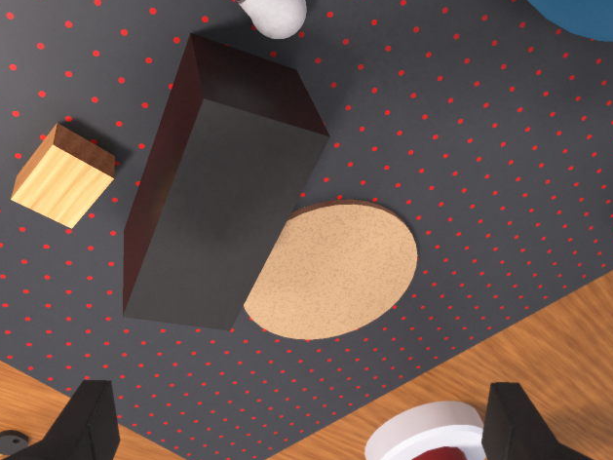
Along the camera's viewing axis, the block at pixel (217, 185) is 7.6 inches out.
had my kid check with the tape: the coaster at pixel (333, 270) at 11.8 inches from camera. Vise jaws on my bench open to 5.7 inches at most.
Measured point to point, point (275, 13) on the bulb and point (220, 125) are 1.8 inches apart.
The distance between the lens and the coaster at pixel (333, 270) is 11.8 inches.
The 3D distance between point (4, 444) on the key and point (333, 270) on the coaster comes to 8.4 inches.
